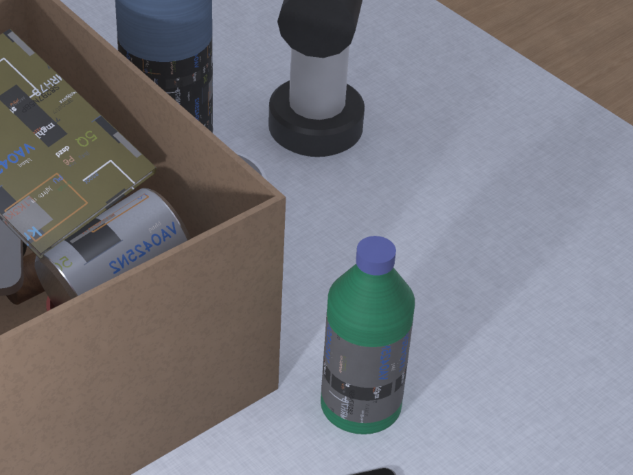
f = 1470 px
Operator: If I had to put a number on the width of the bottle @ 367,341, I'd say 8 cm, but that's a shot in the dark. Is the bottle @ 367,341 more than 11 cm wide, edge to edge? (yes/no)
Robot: no
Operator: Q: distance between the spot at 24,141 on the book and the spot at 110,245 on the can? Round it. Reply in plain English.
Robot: That's roughly 12 cm.
